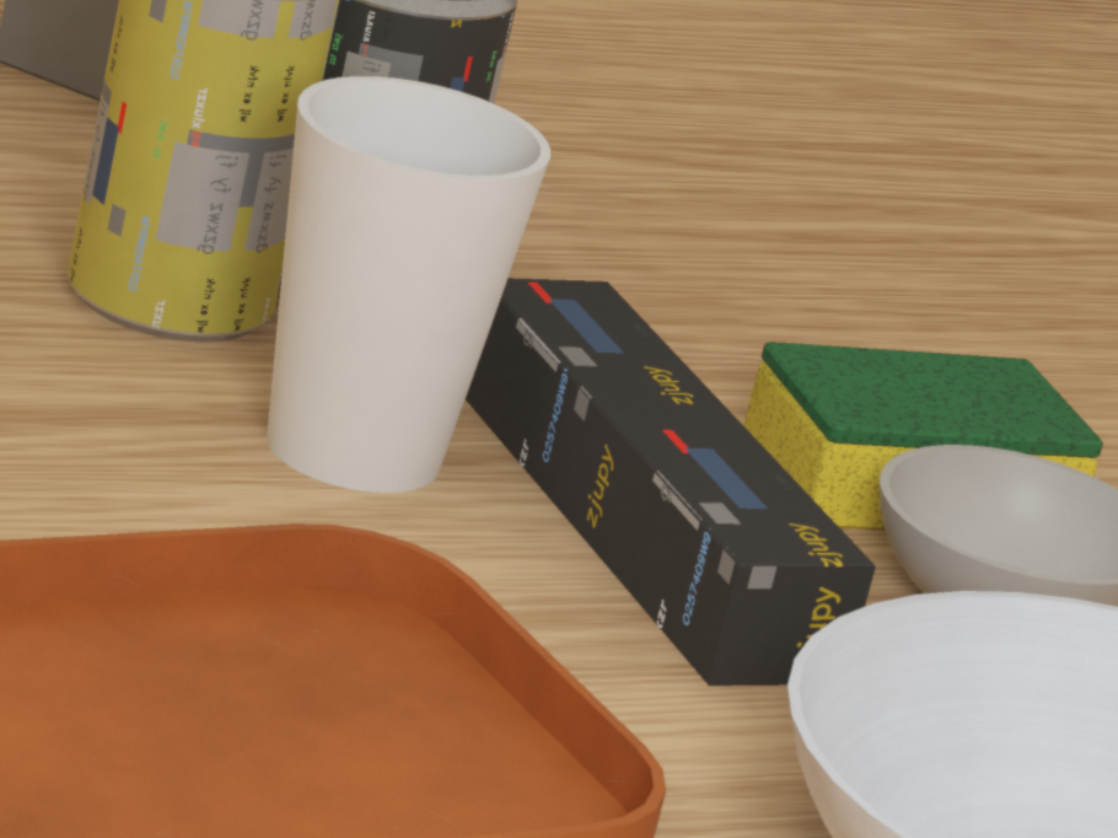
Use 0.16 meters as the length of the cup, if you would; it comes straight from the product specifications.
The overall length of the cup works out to 0.16 meters.
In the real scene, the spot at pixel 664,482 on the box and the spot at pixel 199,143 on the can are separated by 0.25 meters, point to point.
